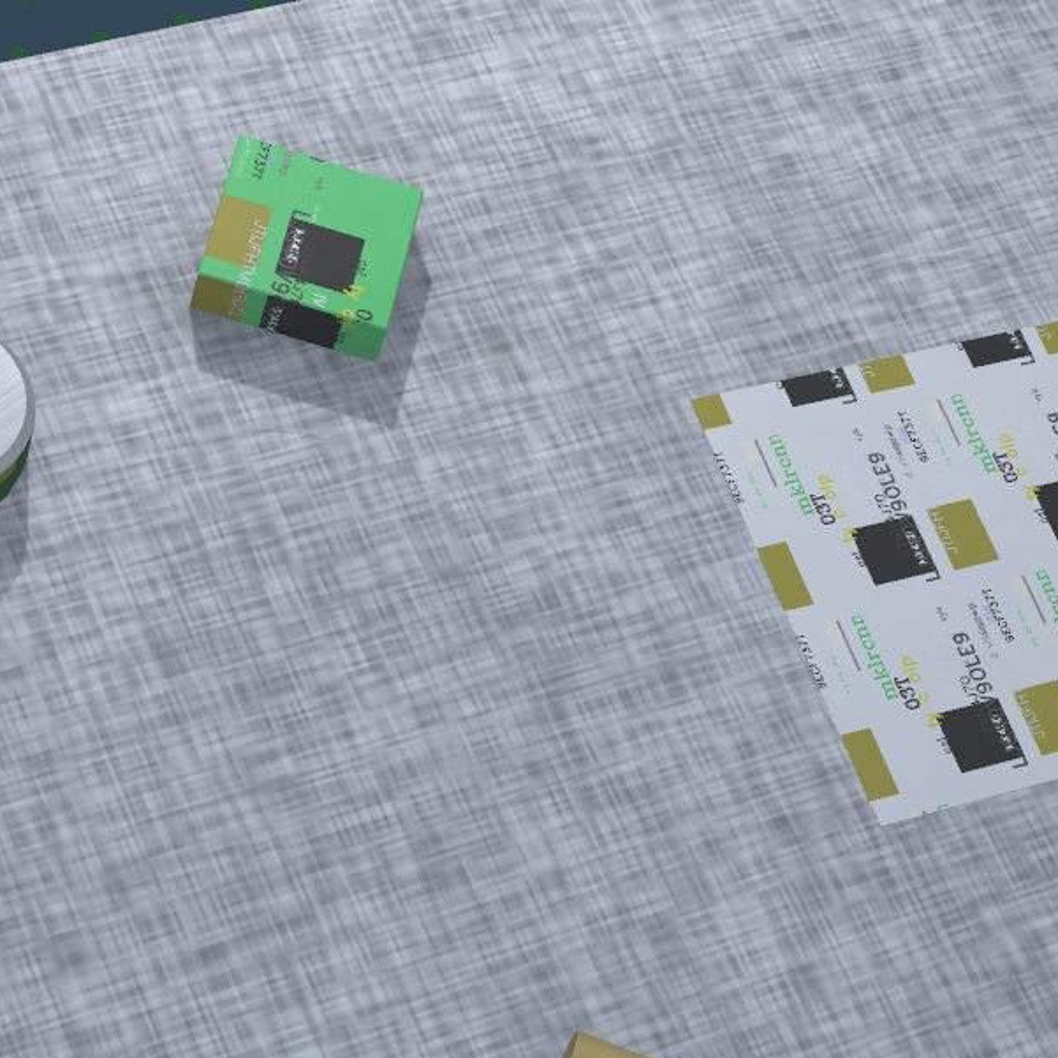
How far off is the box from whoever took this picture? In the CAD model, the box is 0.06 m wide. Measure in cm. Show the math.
Physical size = 6.0 cm (given)
Endpoints: (213, 220), (401, 276)
Apparent size = sqrt((401 - 213)**2 + (276 - 220)**2) = 196 px
Focal length ~ 3250 px
Distance = focal length * physical size / apparent size = 3250 * 6.0 / 196 = 99.5 cm
